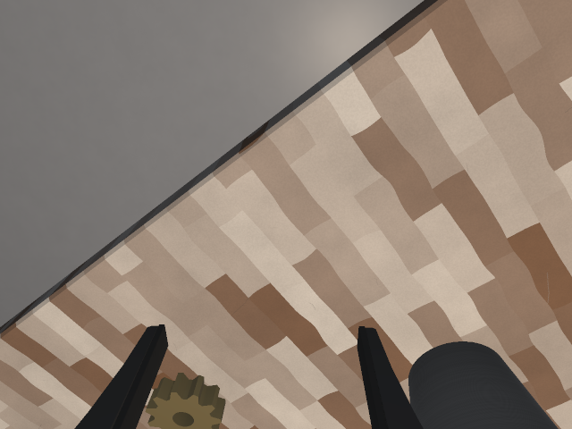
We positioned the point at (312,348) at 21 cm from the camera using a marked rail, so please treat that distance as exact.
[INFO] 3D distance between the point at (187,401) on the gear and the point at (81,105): 97 cm.
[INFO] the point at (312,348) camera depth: 21 cm.
